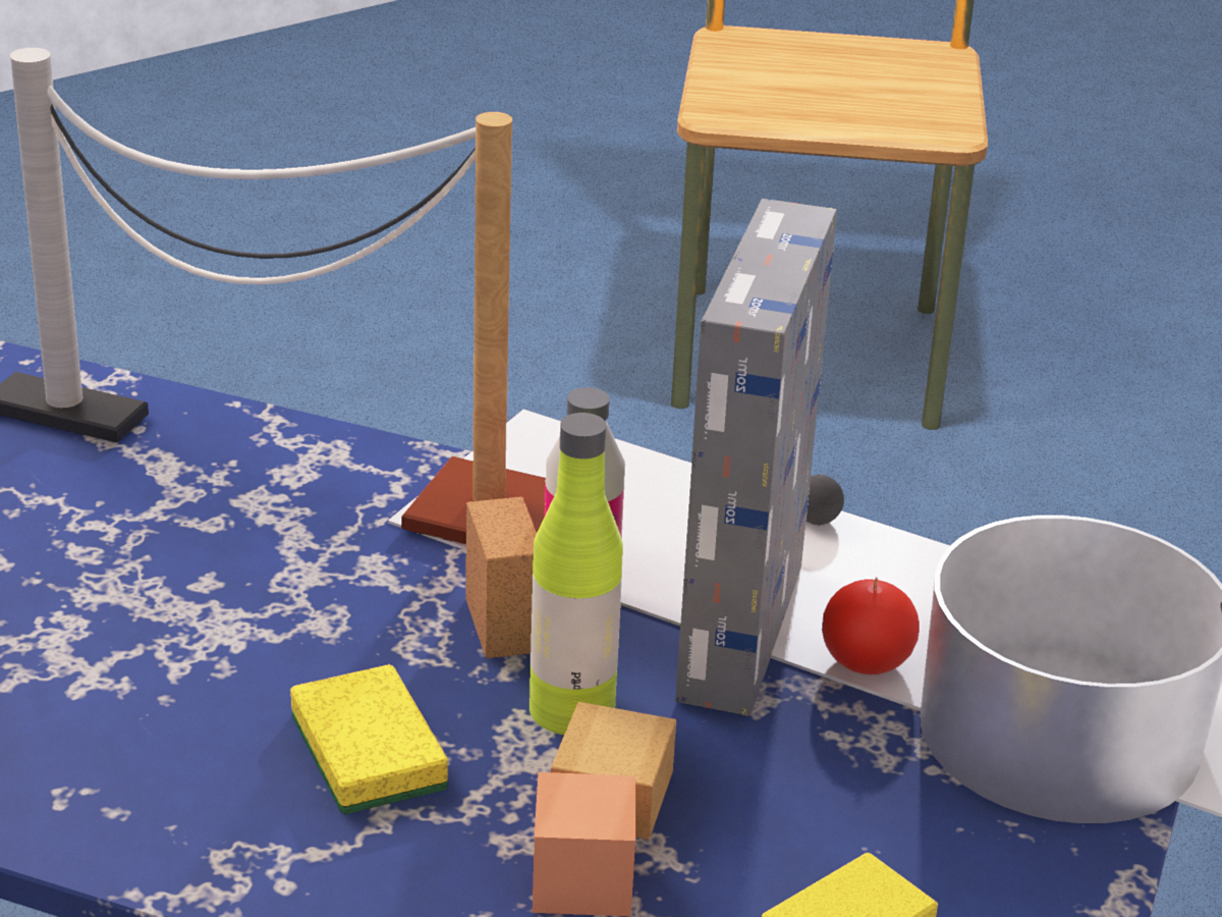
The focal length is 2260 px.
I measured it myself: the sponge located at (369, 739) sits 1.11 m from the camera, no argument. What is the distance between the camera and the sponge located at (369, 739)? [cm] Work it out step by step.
Distance from the camera = 111.0 cm, as given
No estimate is needed, so the answer is 111.0 cm.
